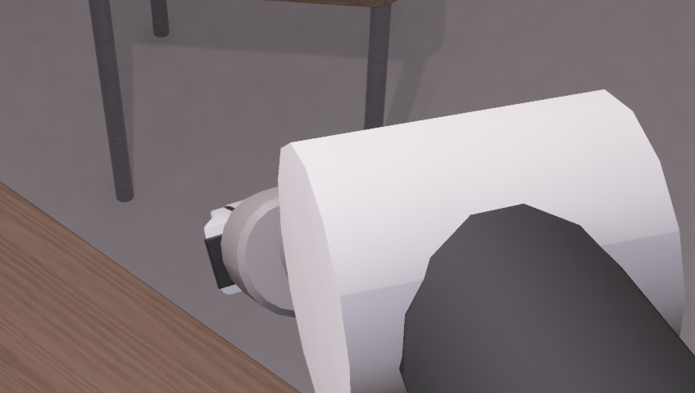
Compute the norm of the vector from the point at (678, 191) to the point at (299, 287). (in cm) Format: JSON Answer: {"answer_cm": 192.7}
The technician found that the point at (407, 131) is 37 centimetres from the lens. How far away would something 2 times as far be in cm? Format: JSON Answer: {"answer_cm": 74}
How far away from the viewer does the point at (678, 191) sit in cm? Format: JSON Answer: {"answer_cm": 224.6}
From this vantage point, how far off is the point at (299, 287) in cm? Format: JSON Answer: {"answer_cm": 39.9}
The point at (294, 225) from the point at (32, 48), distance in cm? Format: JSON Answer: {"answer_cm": 211.3}
